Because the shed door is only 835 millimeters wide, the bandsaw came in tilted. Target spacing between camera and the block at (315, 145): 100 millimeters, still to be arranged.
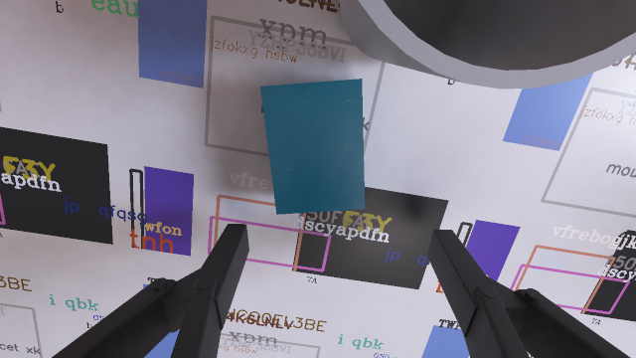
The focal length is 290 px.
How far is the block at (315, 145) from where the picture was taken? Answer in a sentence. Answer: Seen from the camera, the block at (315, 145) lies at a depth of 119 millimeters.
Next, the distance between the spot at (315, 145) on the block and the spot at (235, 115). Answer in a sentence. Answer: As the crow flies, the spot at (315, 145) on the block to the spot at (235, 115) is 47 millimeters.
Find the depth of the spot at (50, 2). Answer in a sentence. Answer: The camera is separated from the spot at (50, 2) by 125 millimeters.
